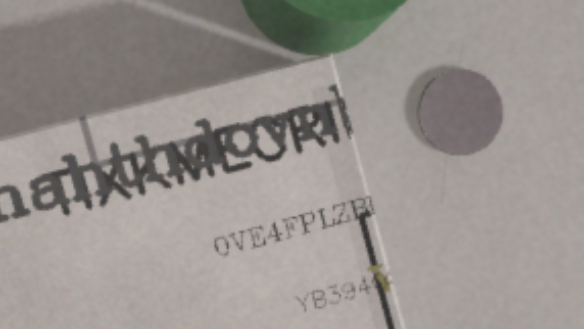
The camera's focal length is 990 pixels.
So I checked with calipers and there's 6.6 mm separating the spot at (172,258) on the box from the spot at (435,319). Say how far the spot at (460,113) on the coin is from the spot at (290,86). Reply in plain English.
My estimate is 4.8 centimeters.
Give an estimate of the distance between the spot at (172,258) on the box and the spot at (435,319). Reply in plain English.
Roughly 6.6 centimeters. The 6.6 mm figure must have the wrong number or unit.
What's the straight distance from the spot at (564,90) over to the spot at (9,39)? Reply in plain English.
Close to 12.4 centimeters.
